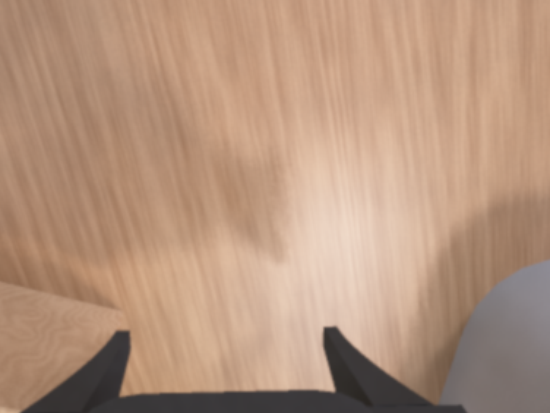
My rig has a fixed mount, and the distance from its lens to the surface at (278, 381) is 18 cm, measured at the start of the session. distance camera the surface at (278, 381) Depth: 18 cm.
